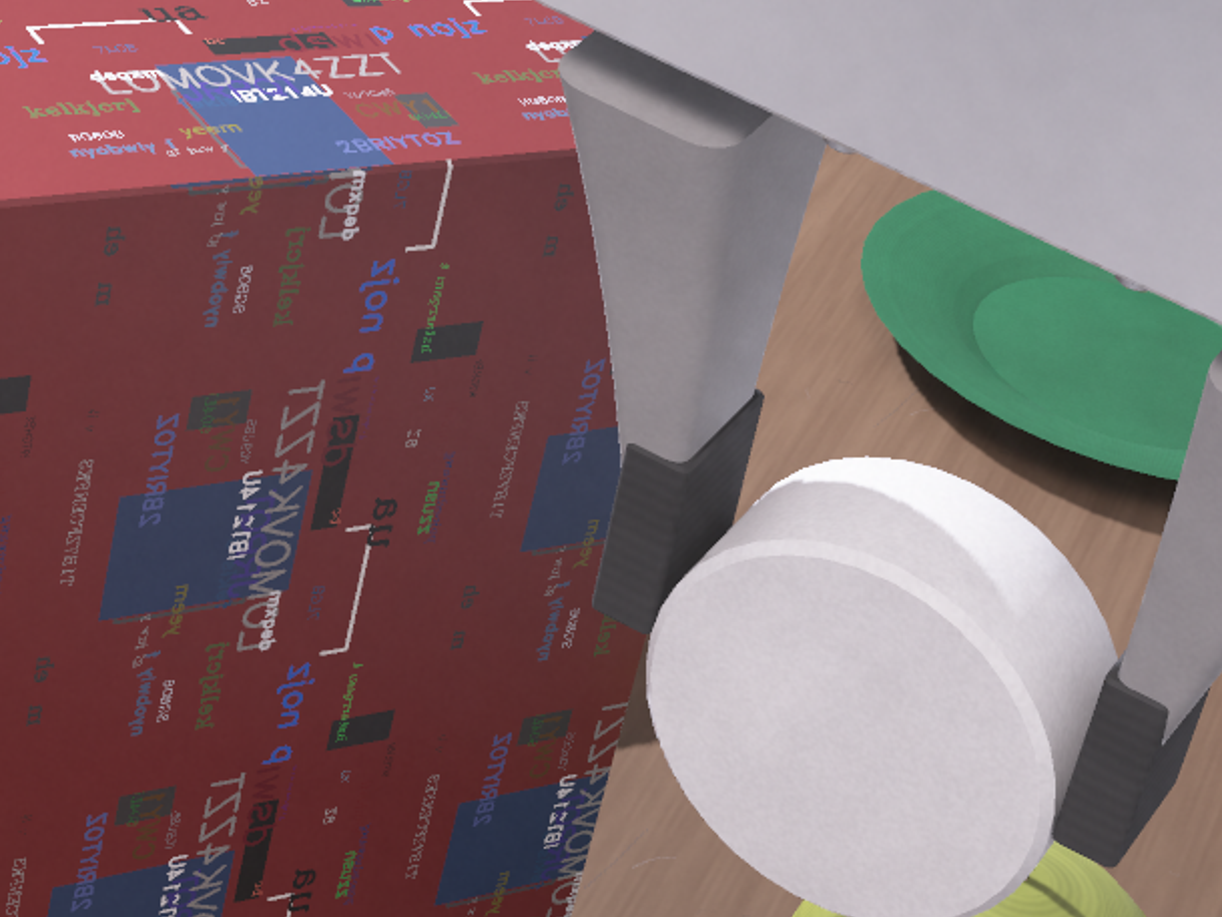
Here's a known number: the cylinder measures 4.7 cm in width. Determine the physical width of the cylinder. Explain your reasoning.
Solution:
Physical span = 4.7 cm (given)
So the width is 4.7 cm.
